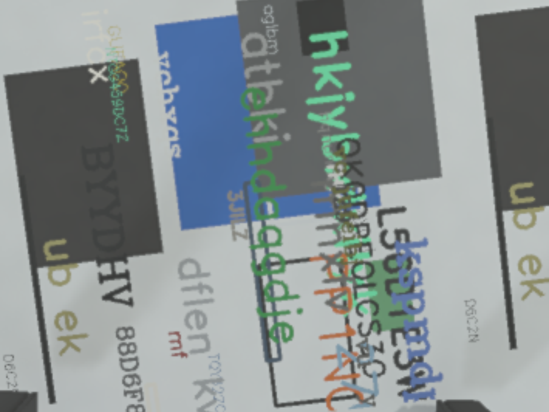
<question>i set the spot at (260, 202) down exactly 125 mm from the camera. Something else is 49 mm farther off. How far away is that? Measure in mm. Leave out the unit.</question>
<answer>174</answer>
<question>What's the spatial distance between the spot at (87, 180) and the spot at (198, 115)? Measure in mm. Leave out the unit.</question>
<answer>30</answer>
